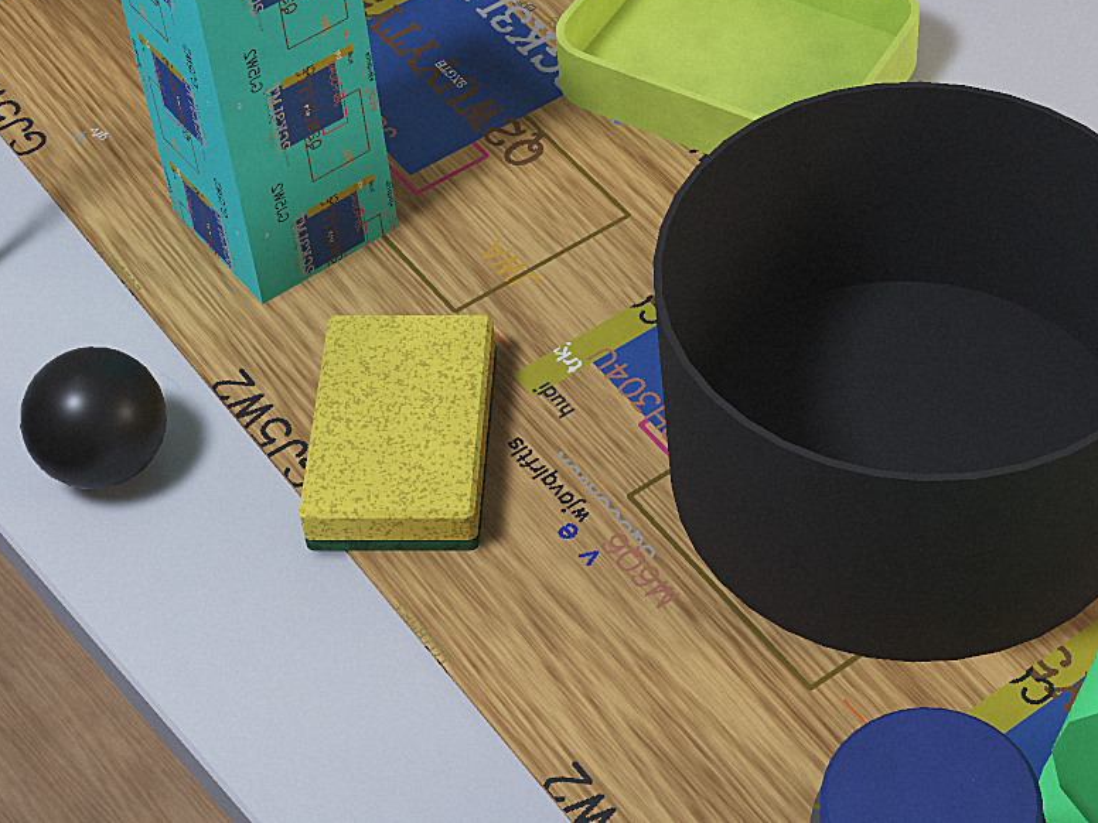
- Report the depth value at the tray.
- about 119.5 cm
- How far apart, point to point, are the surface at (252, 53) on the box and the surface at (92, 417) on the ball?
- about 15.5 cm
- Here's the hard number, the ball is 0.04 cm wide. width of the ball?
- That 0.04 cm doesn't fit this picture. I'd estimate 5.5 cm.
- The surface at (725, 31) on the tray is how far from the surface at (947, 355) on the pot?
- about 22.3 cm
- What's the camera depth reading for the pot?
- about 105.7 cm
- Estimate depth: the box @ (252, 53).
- about 99.4 cm
